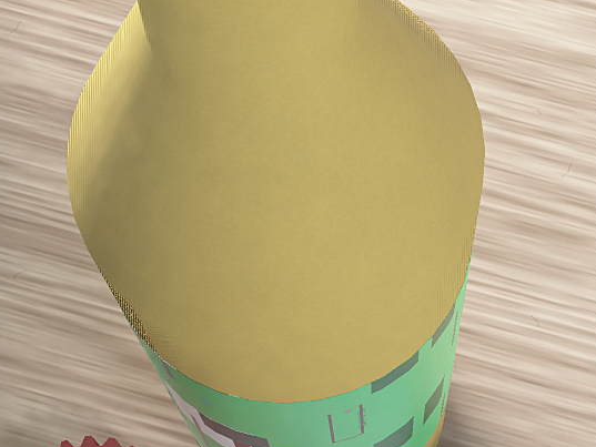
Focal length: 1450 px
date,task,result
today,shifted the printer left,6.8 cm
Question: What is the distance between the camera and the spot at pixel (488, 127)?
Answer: Looks like 46.7 cm.

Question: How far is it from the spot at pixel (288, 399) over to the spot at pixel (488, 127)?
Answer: I'd say 20.6 cm.

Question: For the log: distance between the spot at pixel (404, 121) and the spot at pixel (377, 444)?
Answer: Somewhere around 12.8 cm.

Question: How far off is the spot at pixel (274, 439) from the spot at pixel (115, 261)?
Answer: Around 8.1 cm, point to point.

